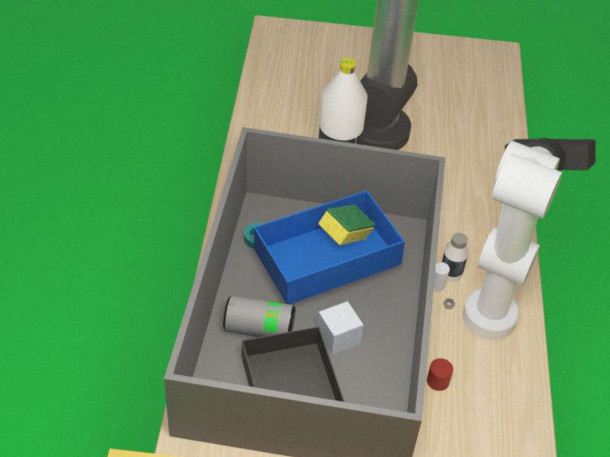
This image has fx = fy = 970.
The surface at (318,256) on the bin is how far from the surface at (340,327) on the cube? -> 0.18 metres
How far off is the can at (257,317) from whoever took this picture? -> 1.72 metres
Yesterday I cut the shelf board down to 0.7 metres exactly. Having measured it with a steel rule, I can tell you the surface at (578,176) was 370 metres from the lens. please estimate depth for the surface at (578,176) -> That 370 metres doesn't fit this picture. I'd estimate 3.24 metres.
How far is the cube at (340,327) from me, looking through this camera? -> 1.72 metres
